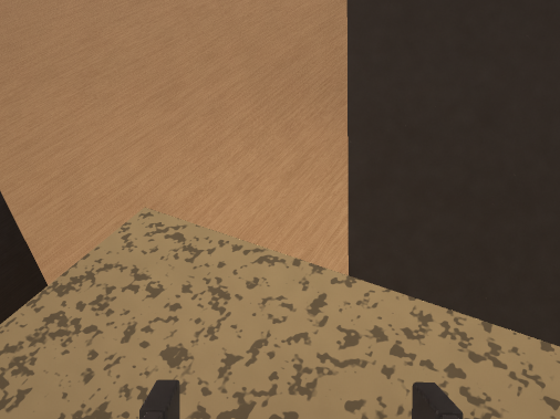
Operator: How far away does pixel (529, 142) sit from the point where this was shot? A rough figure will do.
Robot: 51 cm
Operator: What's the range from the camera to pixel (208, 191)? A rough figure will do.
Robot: 171 cm
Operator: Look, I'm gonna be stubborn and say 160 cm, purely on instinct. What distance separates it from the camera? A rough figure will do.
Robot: 171 cm
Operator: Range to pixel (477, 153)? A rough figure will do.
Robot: 54 cm
